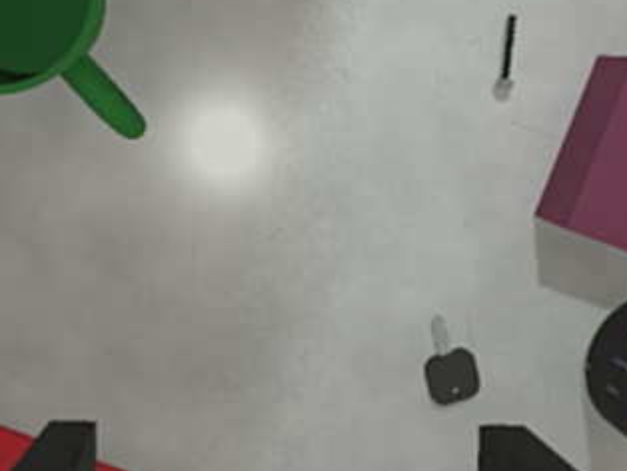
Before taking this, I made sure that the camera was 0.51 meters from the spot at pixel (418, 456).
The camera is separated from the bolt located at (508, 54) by 0.464 meters.
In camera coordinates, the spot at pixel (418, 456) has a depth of 0.51 meters.
